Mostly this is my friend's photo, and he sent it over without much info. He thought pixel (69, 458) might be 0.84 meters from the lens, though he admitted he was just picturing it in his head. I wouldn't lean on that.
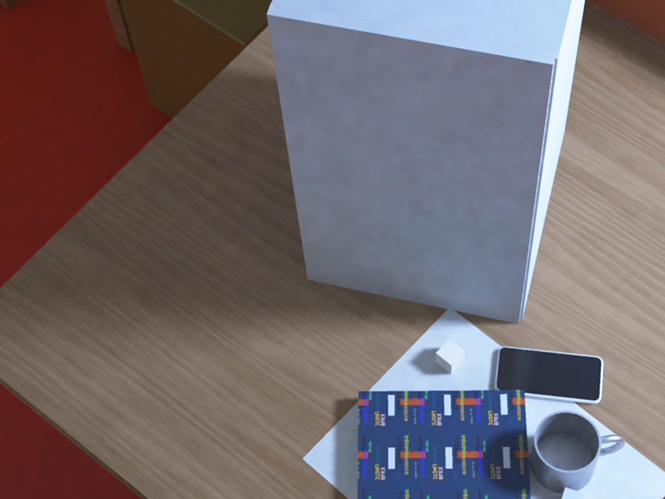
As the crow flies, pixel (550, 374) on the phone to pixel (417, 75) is 0.58 meters.
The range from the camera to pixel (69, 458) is 2.75 meters.
